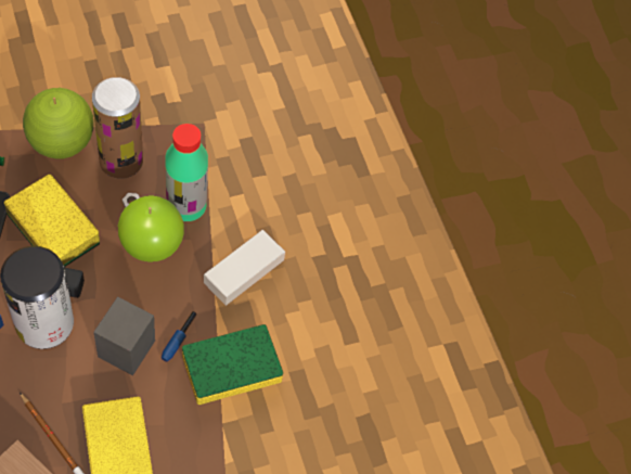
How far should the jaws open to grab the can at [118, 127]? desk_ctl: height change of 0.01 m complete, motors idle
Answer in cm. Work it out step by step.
Depth ≈ 126.7 cm
Opposite edges: (95, 129), (140, 126)
Size in pixels = √((140 − 95)² + (129 − 126)²) = 45 px
Focal length ≈ 1130 px
Actual size = depth × size in pixels / focal length = 126.7 × 45 / 1130 = 5.0 cm
